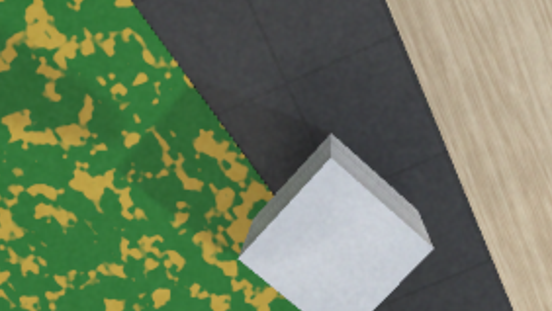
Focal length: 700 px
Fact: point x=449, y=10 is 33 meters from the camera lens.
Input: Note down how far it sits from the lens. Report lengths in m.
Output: Roughly 0.9 meters. The 33 meters figure must have the wrong number or unit.
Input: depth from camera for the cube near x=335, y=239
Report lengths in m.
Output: Approx. 0.199 meters.
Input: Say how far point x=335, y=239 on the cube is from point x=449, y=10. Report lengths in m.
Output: Approx. 0.763 meters.
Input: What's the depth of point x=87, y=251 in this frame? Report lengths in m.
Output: Approx. 0.249 meters.
